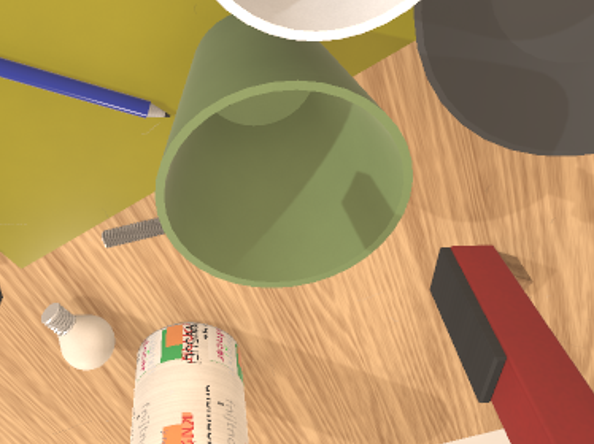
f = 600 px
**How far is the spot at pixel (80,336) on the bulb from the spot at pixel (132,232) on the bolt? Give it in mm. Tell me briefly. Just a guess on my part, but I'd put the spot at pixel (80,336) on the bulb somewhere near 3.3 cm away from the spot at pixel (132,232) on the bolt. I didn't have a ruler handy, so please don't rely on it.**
Around 75 mm, point to point.

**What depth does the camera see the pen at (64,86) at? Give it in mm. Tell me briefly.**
Around 250 mm.

